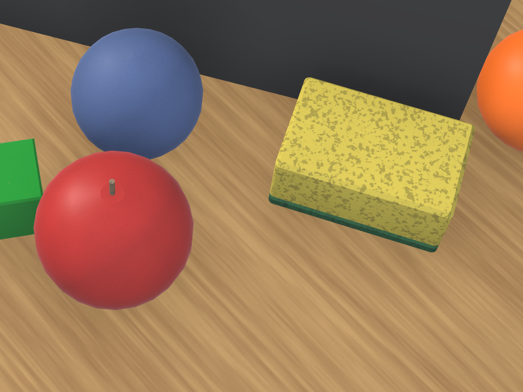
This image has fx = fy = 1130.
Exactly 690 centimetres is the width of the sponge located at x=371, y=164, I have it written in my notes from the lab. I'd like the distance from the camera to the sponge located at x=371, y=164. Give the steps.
690 centimetres can't be right, so I'll go by the picture.
Physical size ≈ 8.8 cm
Edges: (283, 139), (459, 190)
Size in pixels = sqrt((459 - 283)^2 + (190 - 139)^2) = 183 px
Depth = focal length * physical size / size in pixels = 1130 * 8.8 / 183 = 54.3 cm
